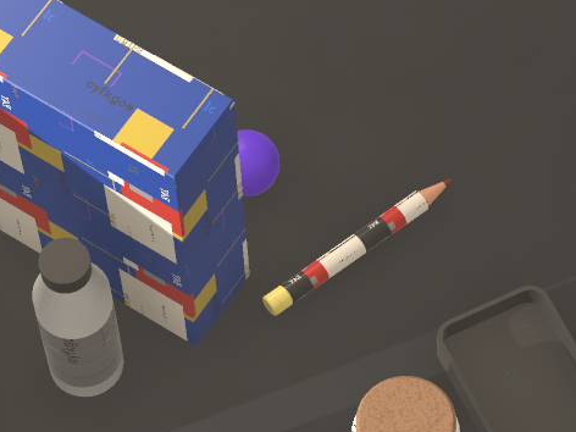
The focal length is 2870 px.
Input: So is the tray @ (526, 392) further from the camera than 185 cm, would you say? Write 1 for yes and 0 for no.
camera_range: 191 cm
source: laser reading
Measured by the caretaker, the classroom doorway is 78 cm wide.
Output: 1
